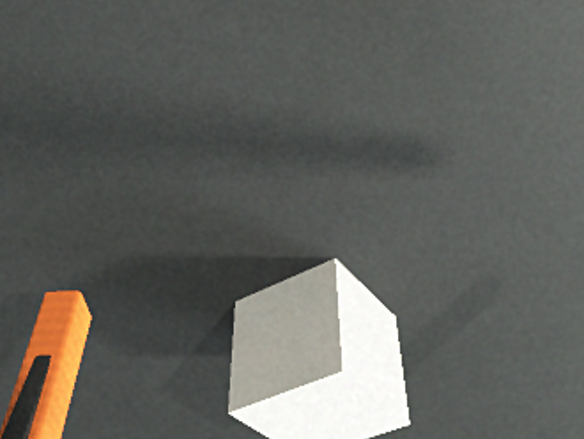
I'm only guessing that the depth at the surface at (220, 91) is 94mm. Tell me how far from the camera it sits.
120mm
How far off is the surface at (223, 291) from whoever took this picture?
164mm
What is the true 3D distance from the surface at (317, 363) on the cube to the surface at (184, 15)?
73mm
